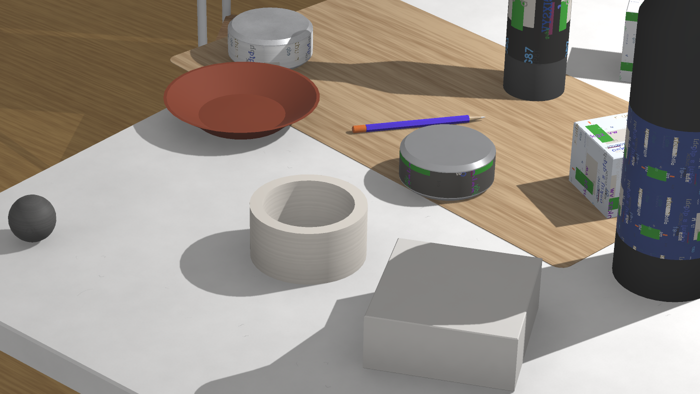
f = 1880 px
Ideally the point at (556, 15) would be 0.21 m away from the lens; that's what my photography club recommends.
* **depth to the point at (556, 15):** 1.77 m
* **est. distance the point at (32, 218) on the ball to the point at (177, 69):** 2.4 m
